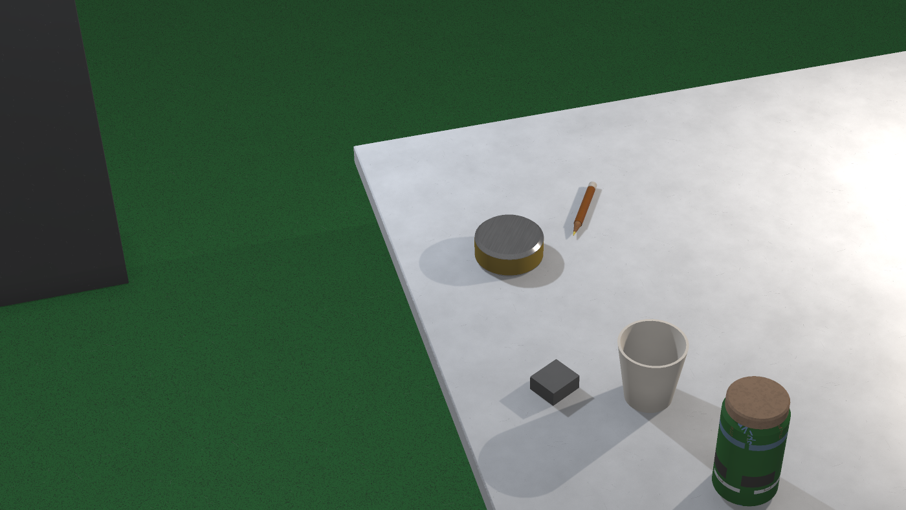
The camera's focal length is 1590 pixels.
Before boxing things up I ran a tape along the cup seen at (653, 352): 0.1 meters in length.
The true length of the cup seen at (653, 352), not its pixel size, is 0.1 meters.
